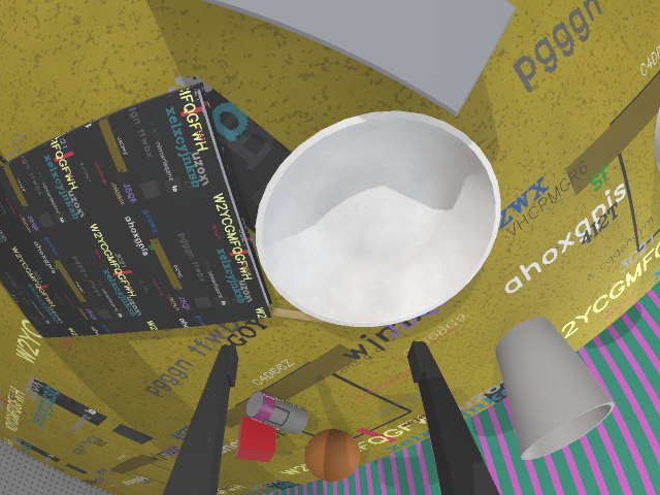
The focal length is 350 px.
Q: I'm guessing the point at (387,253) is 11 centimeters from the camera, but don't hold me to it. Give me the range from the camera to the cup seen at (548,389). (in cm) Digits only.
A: 19.8
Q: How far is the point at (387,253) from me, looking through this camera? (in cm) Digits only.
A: 19.6
